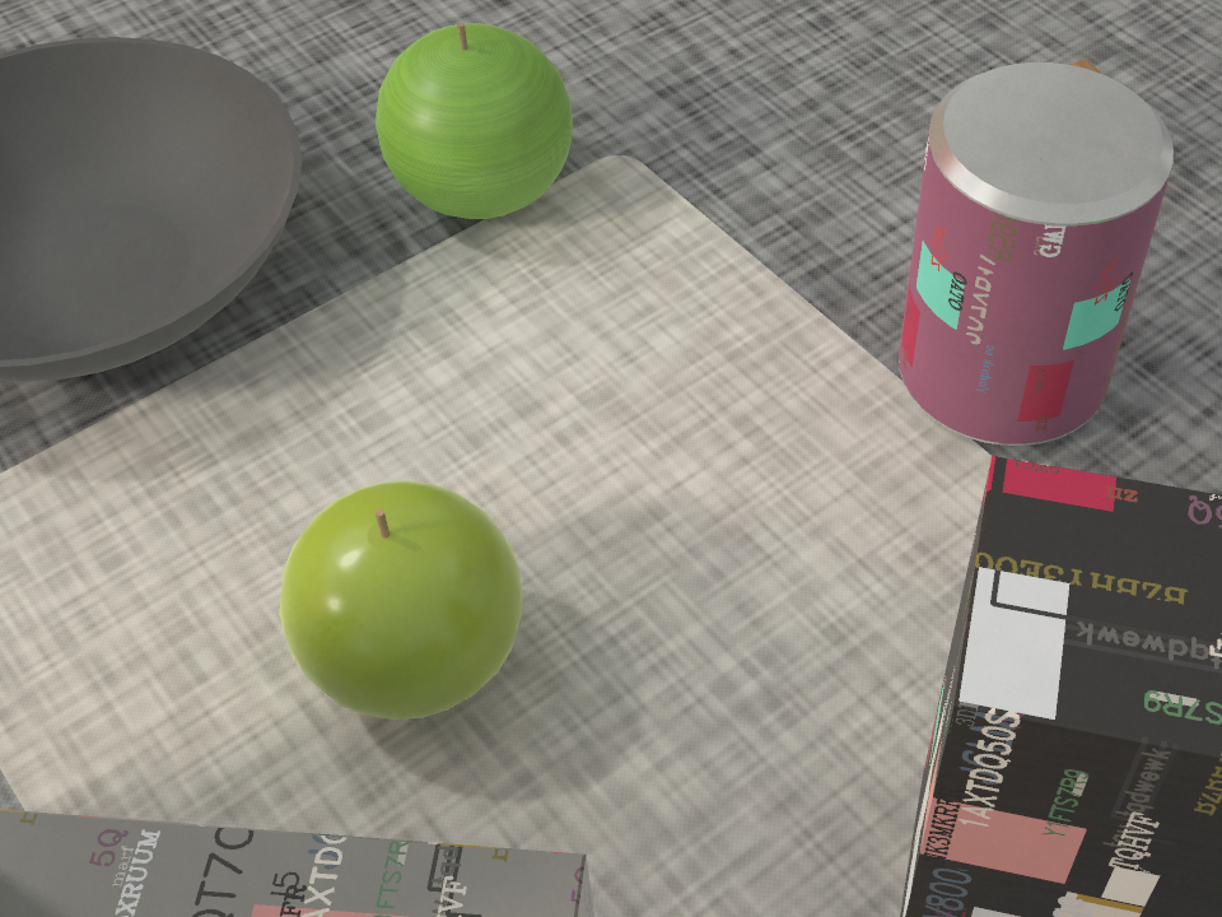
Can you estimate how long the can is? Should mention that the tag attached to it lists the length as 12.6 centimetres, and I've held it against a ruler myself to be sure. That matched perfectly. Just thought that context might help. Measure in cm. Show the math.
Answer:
Physical span = 12.6 cm (your figure)
Answer: 12.6 cm
